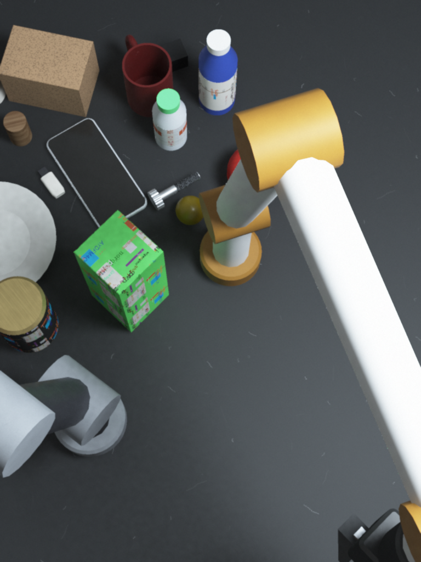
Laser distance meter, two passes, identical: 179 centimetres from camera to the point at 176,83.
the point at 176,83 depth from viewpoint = 179 centimetres
